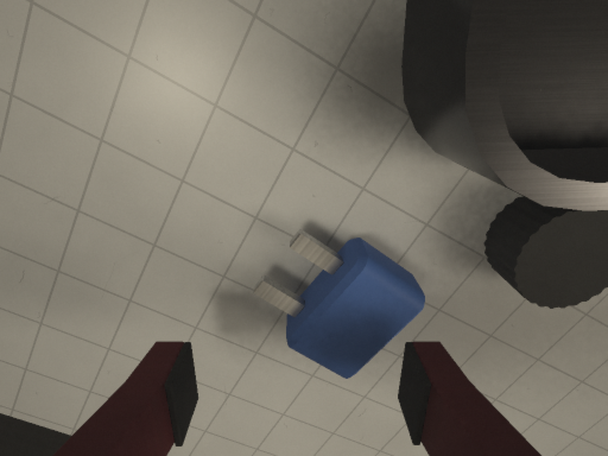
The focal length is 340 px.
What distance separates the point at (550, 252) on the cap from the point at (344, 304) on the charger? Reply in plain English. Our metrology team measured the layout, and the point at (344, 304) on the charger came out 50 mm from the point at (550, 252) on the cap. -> Straight-line distance, the point at (550, 252) on the cap to the point at (344, 304) on the charger: 50 mm.
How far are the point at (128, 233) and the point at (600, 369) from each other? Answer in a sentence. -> The vector from the point at (128, 233) to the point at (600, 369) has a length of 156 mm.
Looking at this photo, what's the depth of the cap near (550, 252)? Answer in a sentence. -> The camera is separated from the cap near (550, 252) by 80 mm.
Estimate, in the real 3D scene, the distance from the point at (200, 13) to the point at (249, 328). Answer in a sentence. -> From the point at (200, 13) to the point at (249, 328) it is 84 mm.
